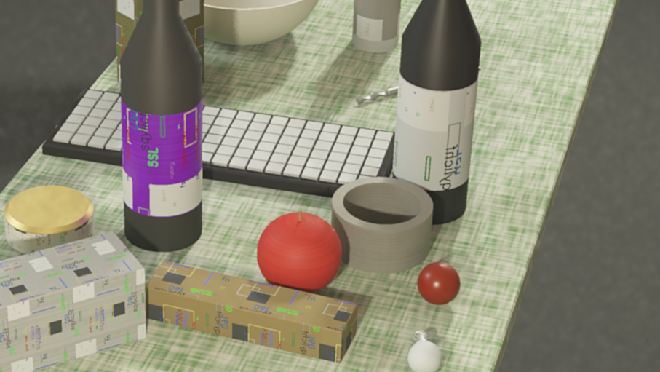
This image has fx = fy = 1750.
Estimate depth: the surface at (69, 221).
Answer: It's about 1.65 m away.
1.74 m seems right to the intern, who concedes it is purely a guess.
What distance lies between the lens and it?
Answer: Its depth is about 1.65 m.
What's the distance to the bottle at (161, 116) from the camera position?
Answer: It's roughly 1.6 m from the lens.
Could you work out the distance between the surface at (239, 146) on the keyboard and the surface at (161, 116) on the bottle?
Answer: Around 0.23 m, point to point.
